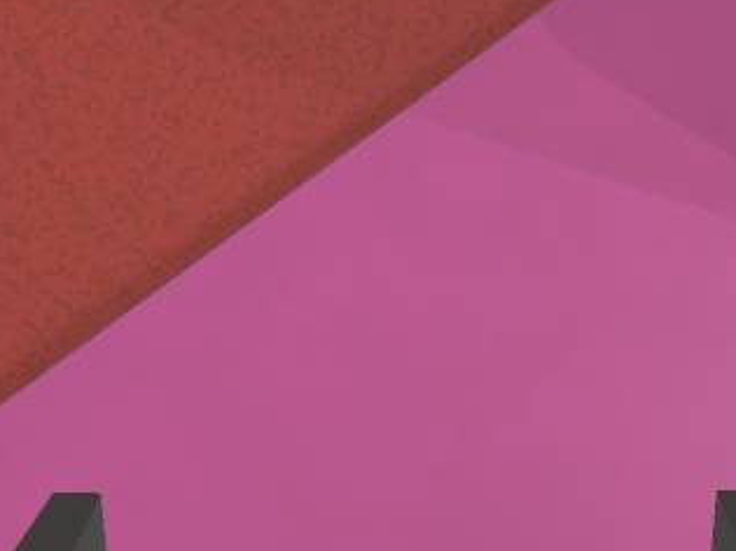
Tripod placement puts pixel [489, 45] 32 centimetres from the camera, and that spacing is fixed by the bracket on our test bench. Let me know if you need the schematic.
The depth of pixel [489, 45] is 32 centimetres.
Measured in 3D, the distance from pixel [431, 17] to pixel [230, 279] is 9.5 centimetres.
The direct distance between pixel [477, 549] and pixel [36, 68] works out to 19.7 centimetres.
